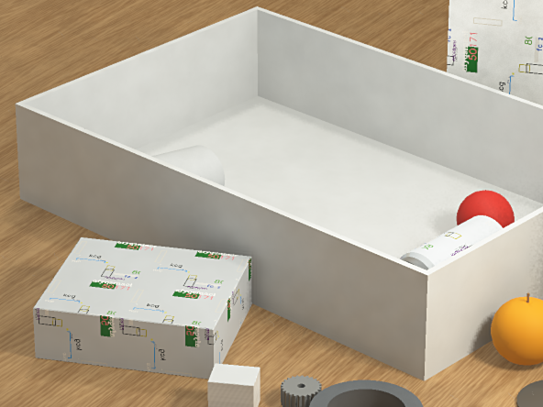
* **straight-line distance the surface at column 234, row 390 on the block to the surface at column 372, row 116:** 0.65 meters
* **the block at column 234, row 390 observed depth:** 2.28 meters
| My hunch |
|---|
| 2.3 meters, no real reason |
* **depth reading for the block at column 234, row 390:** 2.28 meters
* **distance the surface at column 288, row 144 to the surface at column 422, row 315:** 0.56 meters
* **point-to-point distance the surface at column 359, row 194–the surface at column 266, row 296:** 0.29 meters
